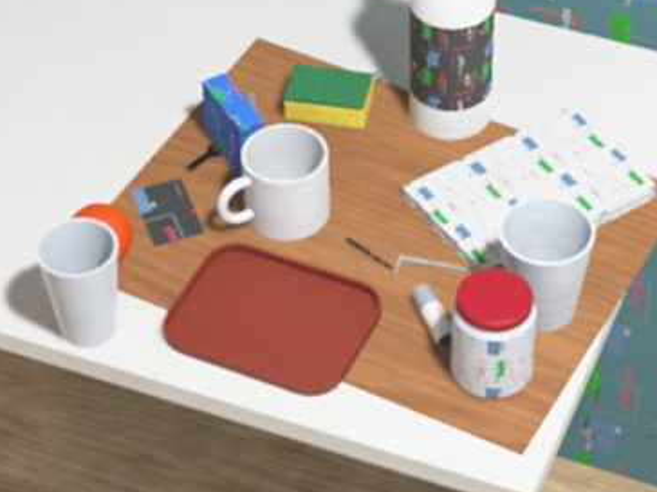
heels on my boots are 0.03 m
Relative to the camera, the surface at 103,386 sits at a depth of 3.25 m.
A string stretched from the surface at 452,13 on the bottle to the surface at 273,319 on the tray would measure 0.36 m.
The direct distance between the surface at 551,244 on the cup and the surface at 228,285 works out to 0.32 m.
